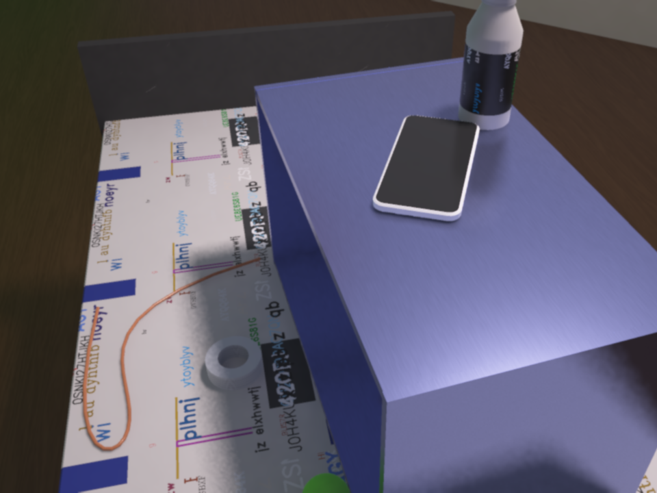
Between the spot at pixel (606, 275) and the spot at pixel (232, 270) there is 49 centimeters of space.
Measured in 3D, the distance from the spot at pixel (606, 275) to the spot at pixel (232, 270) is 49 centimeters.
